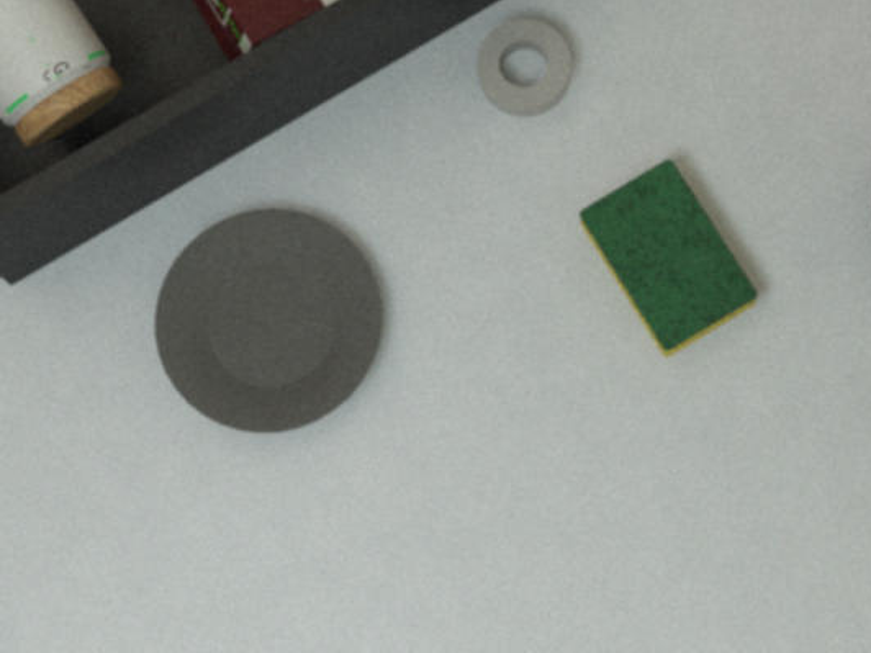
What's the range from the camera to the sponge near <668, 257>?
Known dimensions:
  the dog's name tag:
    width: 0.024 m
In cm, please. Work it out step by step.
Real span ≈ 7.0 cm
Opposite edges: (621, 286), (714, 228)
Span in pixels = √((714 − 621)² + (286 − 228)²) = 110 px
Focal length ≈ 2450 px
Distance = focal length × real span ÷ span in pixels = 2450 × 7.0 ÷ 110 = 155.9 cm
